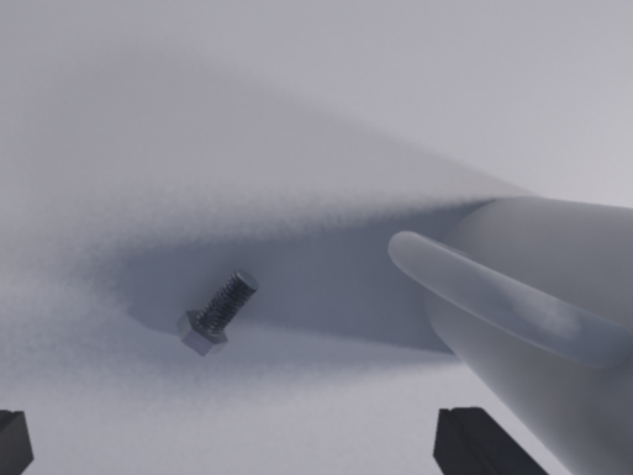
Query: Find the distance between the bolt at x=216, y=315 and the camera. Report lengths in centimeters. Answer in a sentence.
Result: I'd say 13.5 cm.
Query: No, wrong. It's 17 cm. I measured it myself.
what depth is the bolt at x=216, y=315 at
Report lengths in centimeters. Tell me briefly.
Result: 17 cm, going by the figure you gave.
